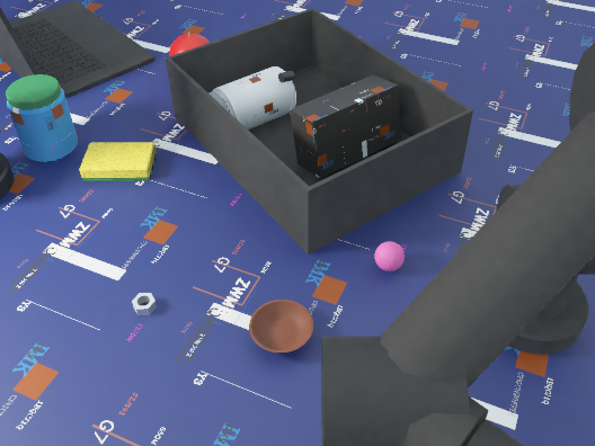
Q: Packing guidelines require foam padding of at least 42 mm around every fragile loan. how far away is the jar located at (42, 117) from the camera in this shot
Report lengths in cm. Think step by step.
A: Real size: about 8.4 cm
Endpoints: (15, 127), (68, 108)
Apparent size = sqrt((68 - 15)^2 + (127 - 108)^2) = 56 px
Focal length: about 660 px
Depth = focal length * real size / apparent size = 660 * 8.4 / 56 = 99.0 cm
